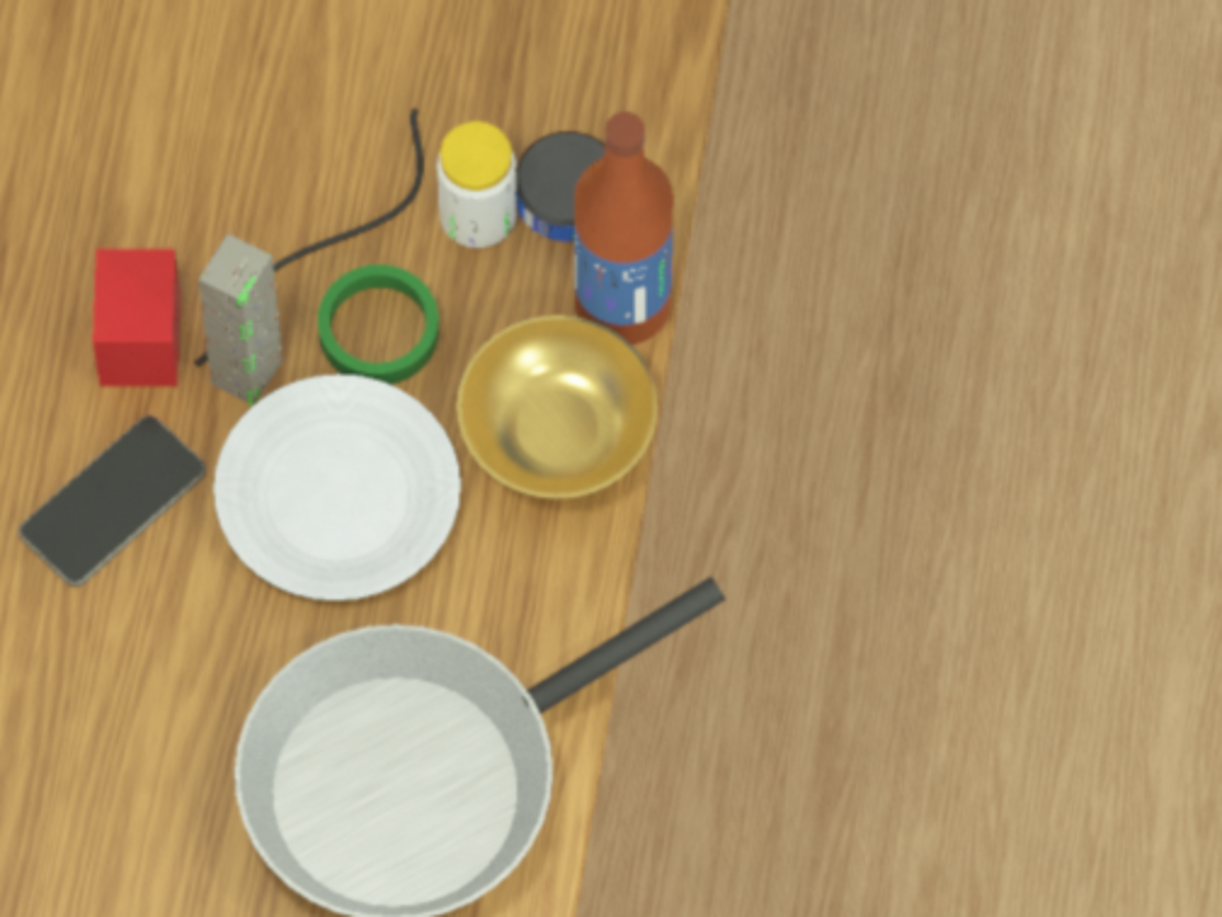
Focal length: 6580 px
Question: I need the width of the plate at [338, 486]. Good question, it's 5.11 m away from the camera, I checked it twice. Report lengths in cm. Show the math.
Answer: Distance from the camera = 511.0 cm (your figure)
Endpoints: (217, 487), (457, 487)
Span in the image = 457 - 217 = 240 px
Actual span = distance from the camera * span in the image / focal length = 511.0 * 240 / 6580 = 18.6 cm
